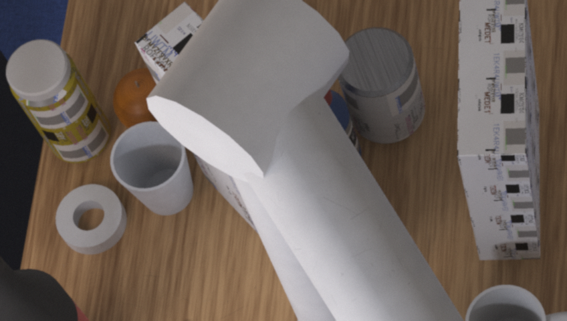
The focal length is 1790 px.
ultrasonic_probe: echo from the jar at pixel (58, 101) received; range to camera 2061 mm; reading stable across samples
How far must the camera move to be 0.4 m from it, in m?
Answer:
1.661
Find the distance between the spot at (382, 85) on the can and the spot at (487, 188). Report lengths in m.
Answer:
0.214
